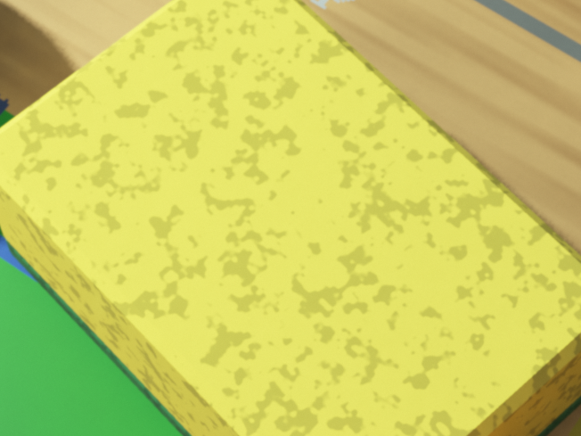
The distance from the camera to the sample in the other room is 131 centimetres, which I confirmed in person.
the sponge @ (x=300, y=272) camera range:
31 centimetres
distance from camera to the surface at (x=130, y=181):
32 centimetres
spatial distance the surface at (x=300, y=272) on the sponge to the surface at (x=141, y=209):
3 centimetres
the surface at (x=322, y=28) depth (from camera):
33 centimetres
